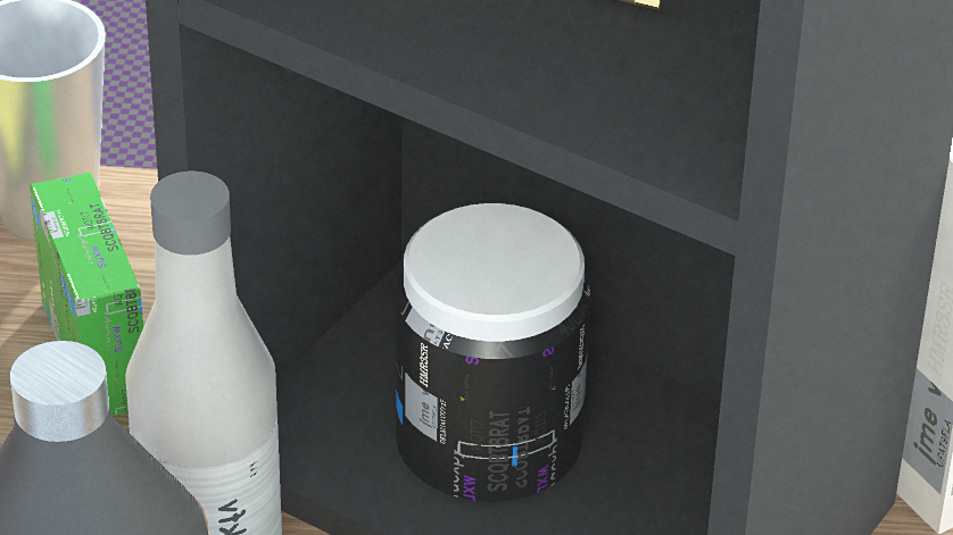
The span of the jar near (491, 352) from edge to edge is 8 cm.
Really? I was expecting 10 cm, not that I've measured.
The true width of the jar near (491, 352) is 8 cm.
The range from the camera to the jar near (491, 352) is 125 cm.
